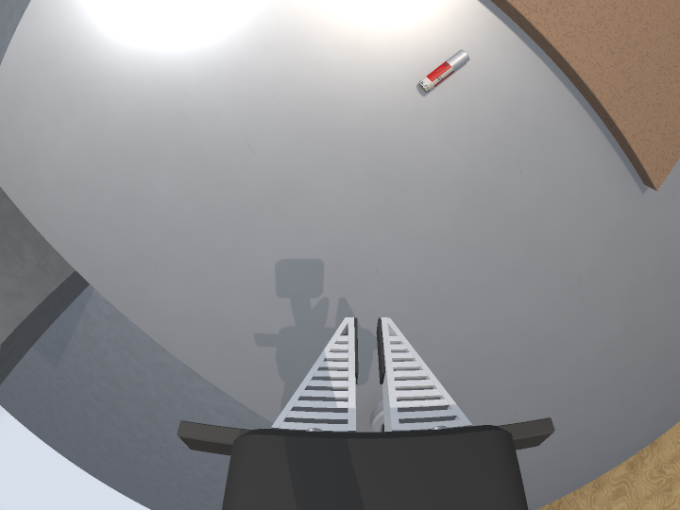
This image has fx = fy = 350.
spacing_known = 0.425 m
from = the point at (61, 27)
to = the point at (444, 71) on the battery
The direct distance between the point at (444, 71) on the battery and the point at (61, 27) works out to 0.425 m.
